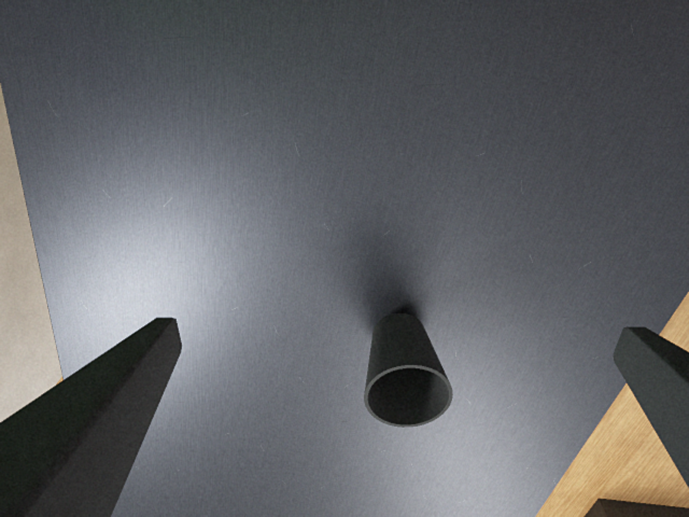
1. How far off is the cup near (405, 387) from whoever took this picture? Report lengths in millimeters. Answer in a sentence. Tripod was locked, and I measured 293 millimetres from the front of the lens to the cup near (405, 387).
The cup near (405, 387) sits 293 millimetres from the camera.
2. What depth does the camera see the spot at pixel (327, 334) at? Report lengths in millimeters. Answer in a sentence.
In camera coordinates, the spot at pixel (327, 334) has a depth of 309 millimetres.
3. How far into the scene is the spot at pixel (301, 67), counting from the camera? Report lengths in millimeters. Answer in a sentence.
The spot at pixel (301, 67) has a depth from the camera of 222 millimetres.
